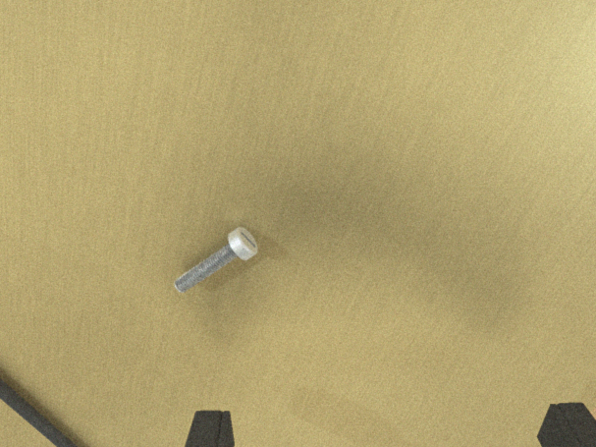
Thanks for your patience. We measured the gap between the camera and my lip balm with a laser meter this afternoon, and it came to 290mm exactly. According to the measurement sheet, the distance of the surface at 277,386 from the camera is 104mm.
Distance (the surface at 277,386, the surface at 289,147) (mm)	58
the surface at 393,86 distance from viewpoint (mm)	70
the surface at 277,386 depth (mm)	104
